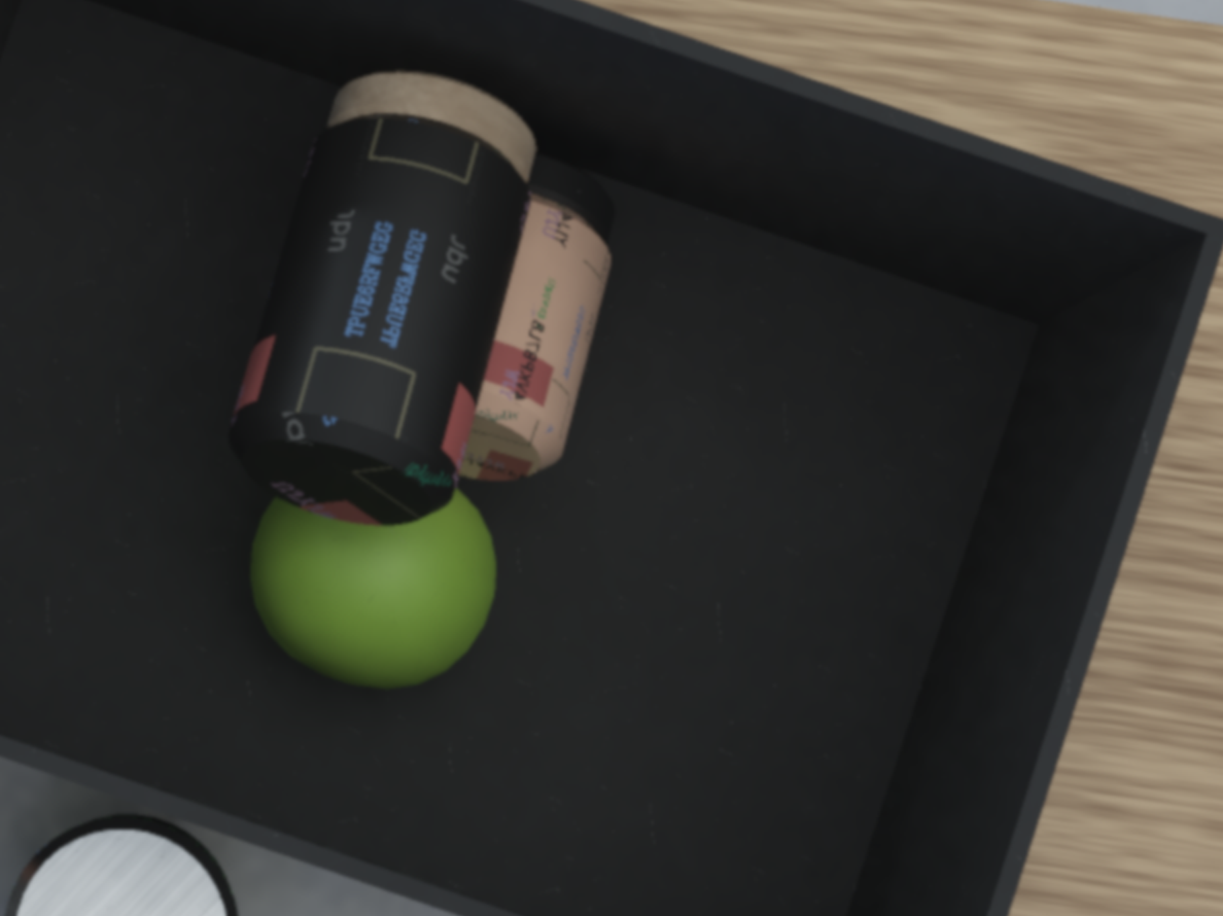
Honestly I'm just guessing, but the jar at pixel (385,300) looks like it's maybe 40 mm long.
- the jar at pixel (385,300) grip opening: 70 mm
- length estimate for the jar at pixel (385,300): 140 mm
